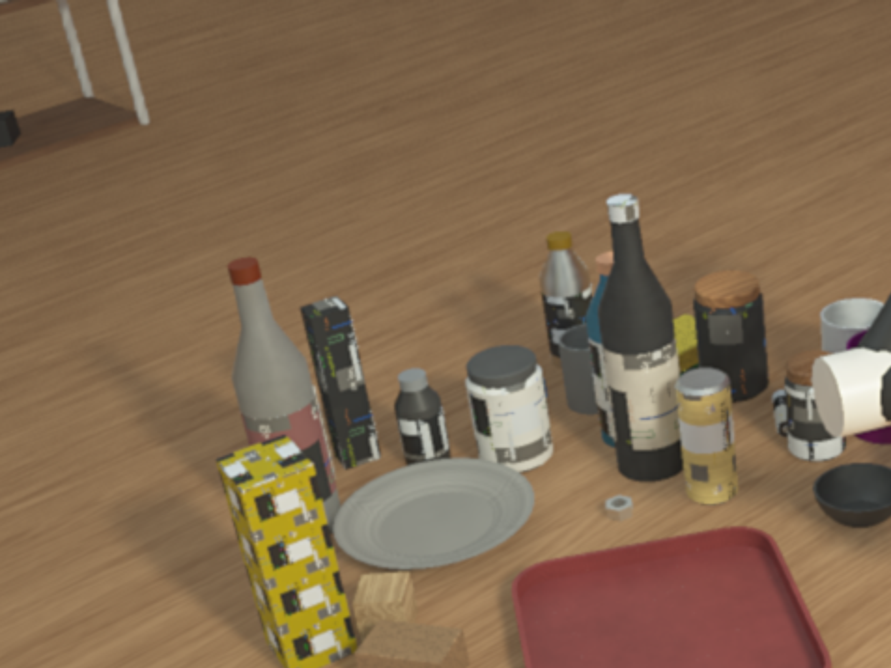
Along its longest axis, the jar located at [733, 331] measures 0.15 meters.
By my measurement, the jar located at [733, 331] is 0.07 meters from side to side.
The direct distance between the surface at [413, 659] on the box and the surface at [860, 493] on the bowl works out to 0.46 meters.
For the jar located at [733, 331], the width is 0.07 meters.
